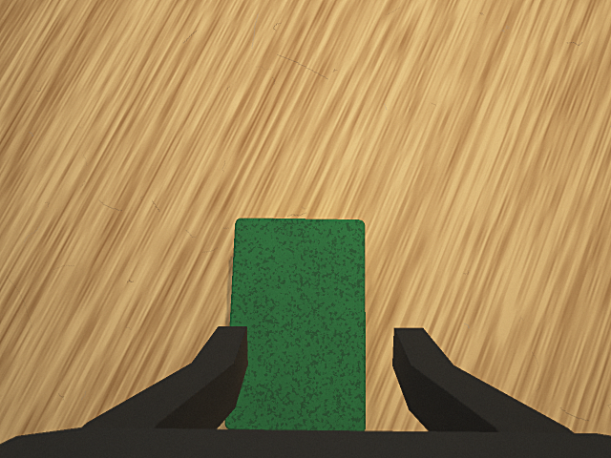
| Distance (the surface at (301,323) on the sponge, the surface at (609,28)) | 10.9 in |
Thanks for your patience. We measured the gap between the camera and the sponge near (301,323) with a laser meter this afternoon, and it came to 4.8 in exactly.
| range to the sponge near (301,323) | 4.8 in |
